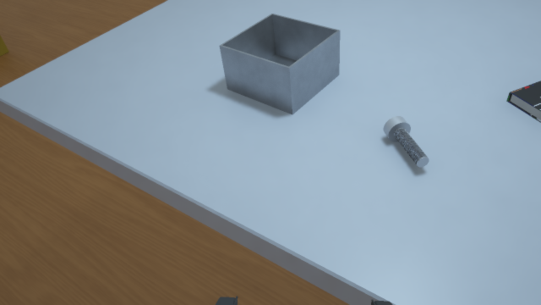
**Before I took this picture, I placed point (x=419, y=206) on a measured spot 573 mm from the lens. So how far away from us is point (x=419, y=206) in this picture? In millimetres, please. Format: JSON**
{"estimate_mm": 573}

